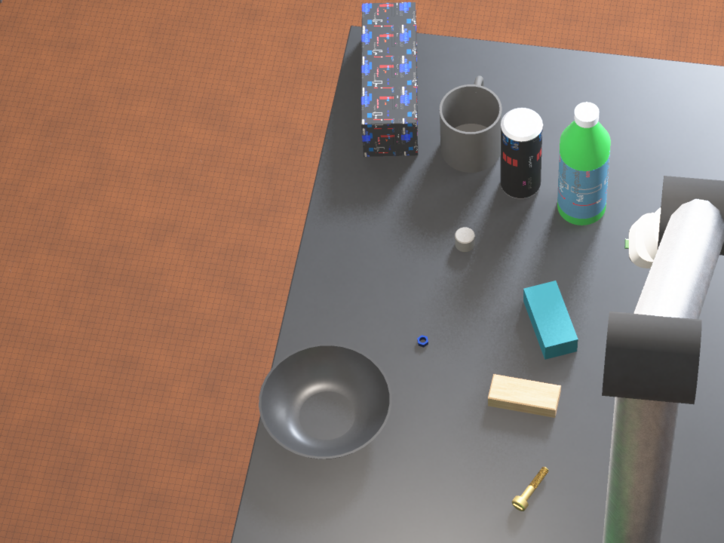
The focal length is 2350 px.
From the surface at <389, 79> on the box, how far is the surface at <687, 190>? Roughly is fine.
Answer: 0.8 meters
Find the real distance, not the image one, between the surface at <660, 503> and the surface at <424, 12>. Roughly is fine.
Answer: 2.2 meters
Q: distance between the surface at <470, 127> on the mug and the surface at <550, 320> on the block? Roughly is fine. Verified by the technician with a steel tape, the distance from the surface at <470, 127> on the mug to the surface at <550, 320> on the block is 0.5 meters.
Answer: 0.5 meters
